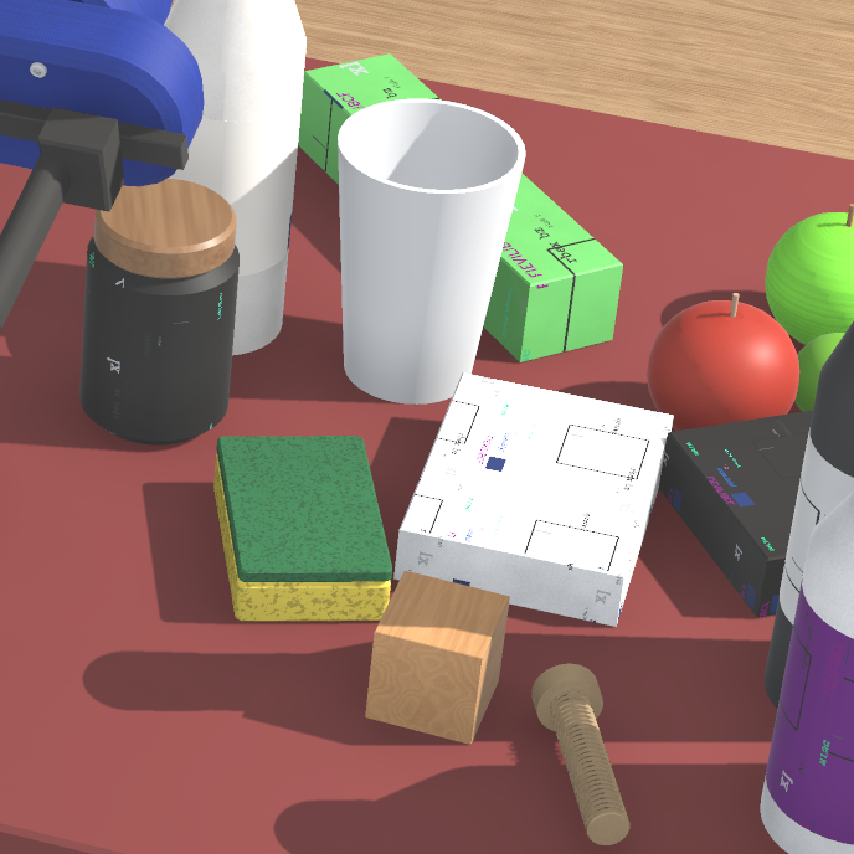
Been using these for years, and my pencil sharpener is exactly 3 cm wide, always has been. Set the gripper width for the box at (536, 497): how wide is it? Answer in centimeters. 9 cm
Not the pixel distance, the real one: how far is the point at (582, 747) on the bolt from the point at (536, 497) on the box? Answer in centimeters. 15 cm
